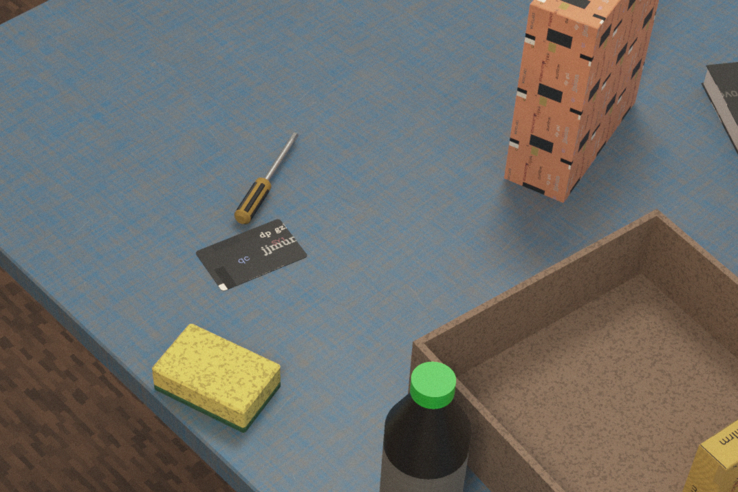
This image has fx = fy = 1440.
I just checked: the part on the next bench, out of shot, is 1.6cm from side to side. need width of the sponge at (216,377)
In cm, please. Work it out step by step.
Distance ≈ 116.4 cm
Edges: (199, 411), (232, 343)
Size in pixels = √((232 − 199)² + (411 − 343)²) = 76 px
True size = distance × size in pixels ÷ focal length = 116.4 × 76 ÷ 1440 = 6.1 cm
